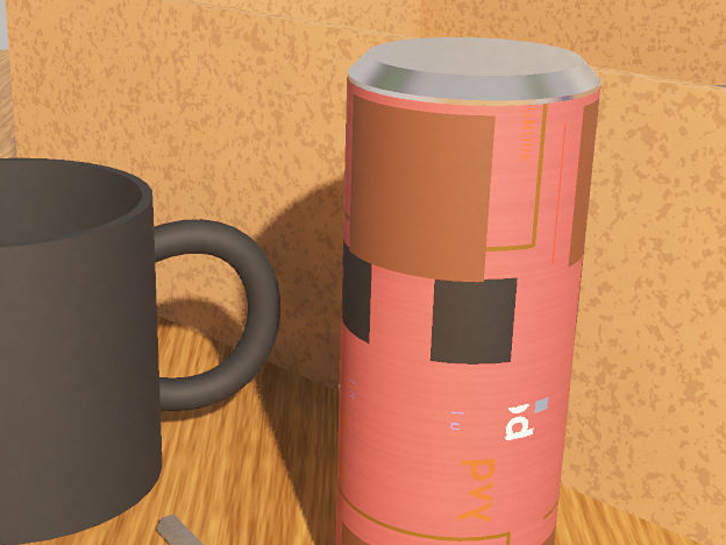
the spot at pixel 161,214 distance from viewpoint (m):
0.469
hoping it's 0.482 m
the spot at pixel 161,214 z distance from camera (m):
0.469
